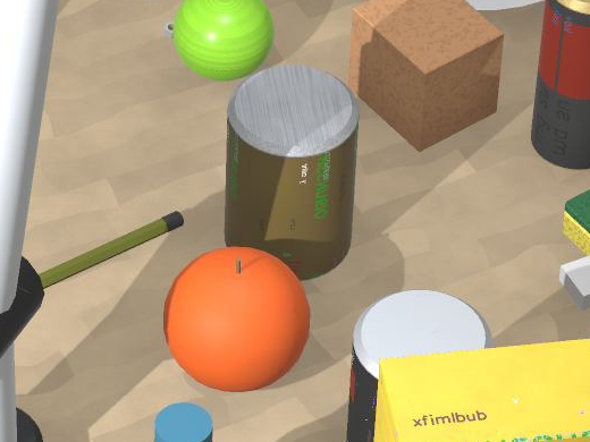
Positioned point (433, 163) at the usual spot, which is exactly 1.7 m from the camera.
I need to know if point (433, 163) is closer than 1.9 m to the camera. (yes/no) yes
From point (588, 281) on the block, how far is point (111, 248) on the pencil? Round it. ~0.2 m
